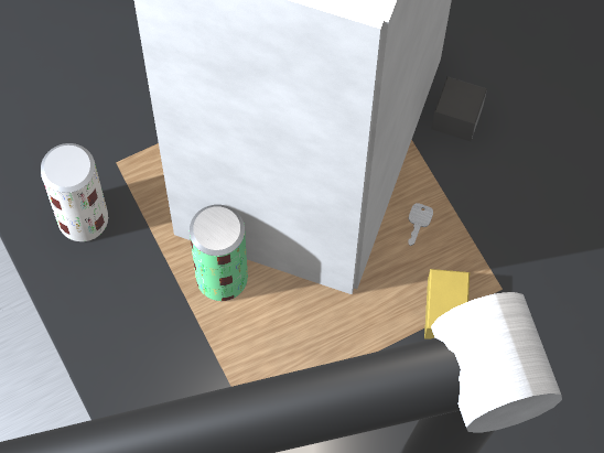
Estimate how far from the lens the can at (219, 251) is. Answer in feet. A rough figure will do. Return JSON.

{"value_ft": 5}

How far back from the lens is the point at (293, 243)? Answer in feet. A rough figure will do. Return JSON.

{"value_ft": 5}

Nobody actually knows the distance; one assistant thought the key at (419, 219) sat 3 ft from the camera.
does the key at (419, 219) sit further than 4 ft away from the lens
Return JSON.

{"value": true}

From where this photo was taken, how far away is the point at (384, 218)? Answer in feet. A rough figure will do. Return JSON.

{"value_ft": 5}

